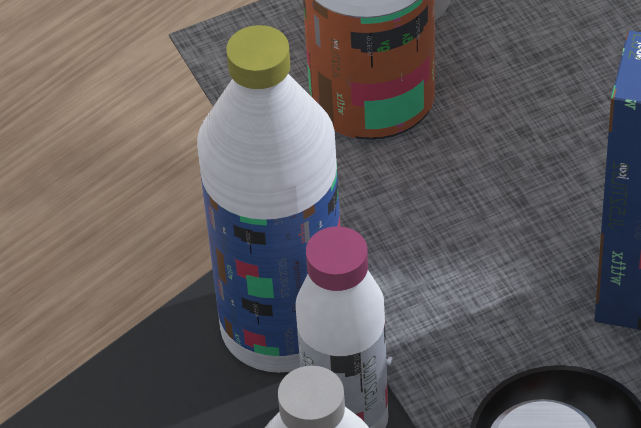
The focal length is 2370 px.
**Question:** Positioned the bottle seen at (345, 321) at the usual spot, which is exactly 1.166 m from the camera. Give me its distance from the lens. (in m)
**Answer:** 1.166 m

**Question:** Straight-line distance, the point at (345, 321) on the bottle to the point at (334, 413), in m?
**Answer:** 0.104 m

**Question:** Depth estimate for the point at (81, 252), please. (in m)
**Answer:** 2.155 m

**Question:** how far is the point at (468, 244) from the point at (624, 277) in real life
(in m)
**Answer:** 0.109 m

